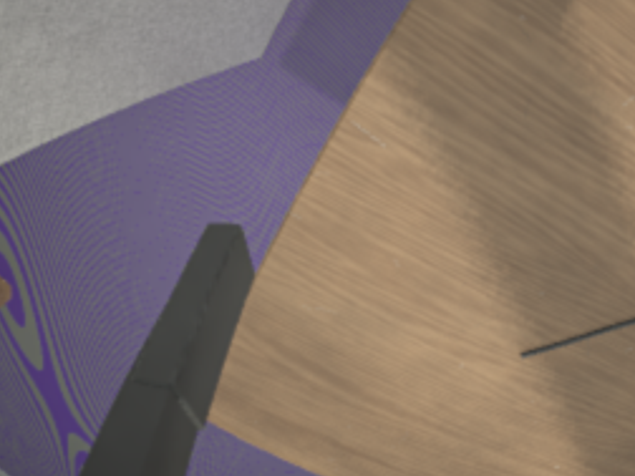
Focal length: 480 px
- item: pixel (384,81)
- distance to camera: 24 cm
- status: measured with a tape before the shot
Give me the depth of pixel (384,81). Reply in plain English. 24 cm, going by the figure you gave.
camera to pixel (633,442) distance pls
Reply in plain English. Depth: 32.4 cm.
